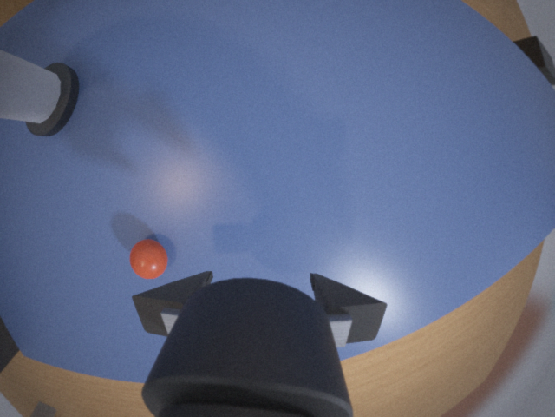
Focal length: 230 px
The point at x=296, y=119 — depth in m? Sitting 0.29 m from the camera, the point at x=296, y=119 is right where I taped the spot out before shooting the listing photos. The answer is 0.29 m.
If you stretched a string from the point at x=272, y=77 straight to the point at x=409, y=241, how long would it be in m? It comes to 0.35 m.
